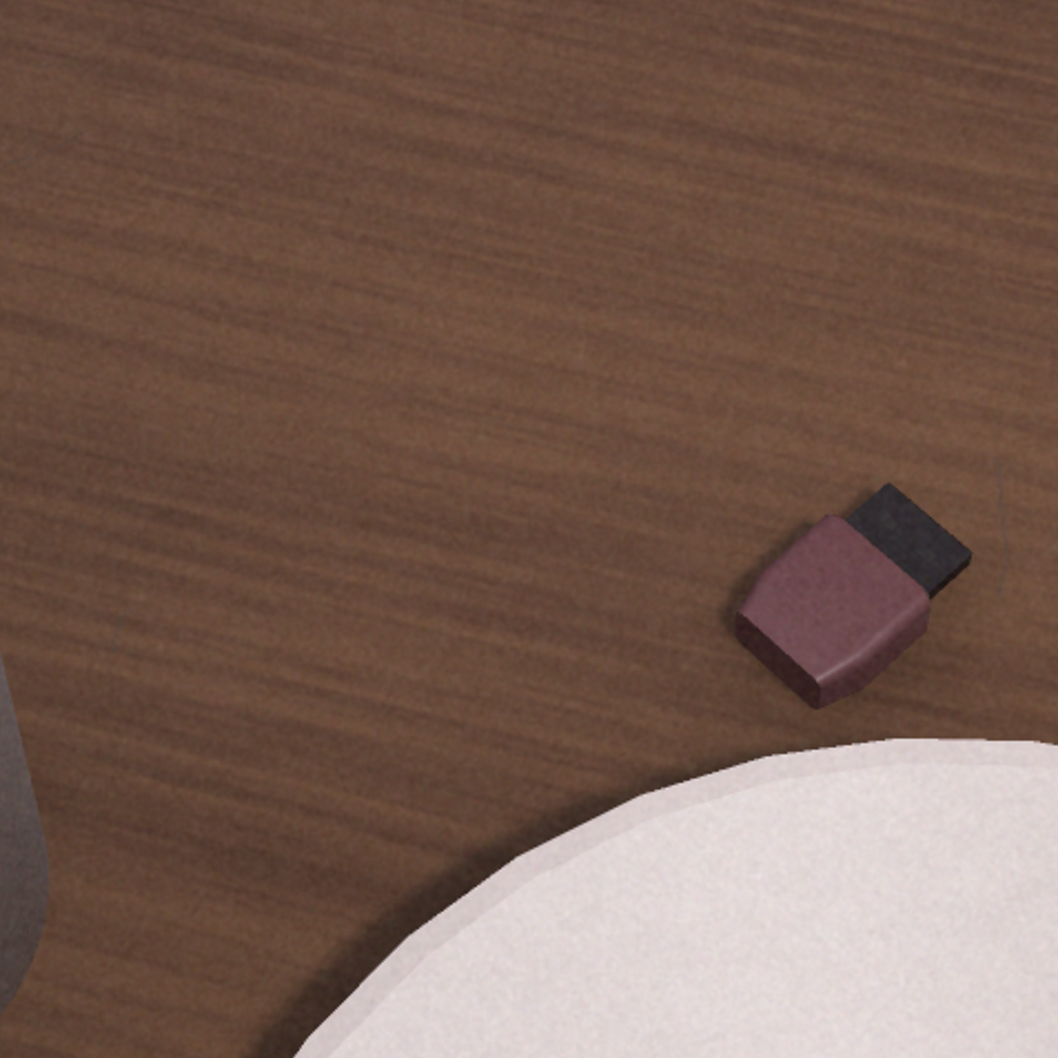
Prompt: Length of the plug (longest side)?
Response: About 2.8 cm

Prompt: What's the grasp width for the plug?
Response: About 1.8 cm

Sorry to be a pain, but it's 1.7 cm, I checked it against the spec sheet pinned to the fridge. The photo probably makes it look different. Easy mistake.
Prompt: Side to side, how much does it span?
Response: 1.7 cm

